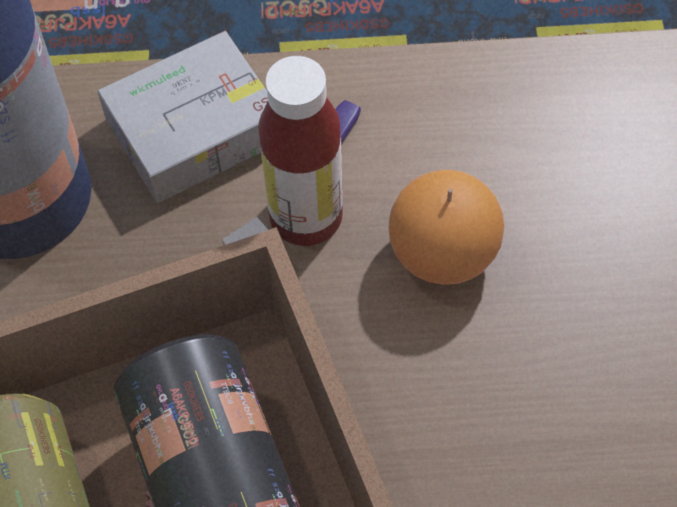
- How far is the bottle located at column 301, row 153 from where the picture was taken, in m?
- ~0.69 meters
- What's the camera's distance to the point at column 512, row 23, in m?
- ~1.72 meters
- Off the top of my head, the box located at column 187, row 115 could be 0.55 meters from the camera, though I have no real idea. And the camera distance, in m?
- ~0.78 meters
